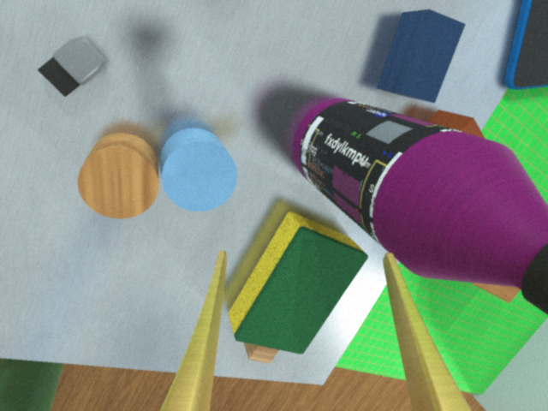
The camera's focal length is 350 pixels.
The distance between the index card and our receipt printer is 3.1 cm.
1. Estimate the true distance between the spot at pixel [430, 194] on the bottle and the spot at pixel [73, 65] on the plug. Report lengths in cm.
19.3
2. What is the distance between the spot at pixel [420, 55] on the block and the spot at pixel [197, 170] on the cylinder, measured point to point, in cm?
16.6
